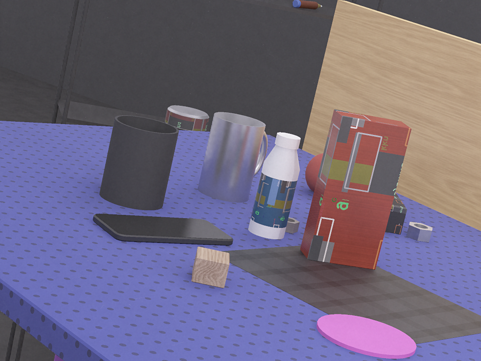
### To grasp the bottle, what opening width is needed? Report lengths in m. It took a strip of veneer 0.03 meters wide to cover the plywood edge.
Approx. 0.04 meters

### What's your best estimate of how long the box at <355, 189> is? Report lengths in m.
Approx. 0.18 meters

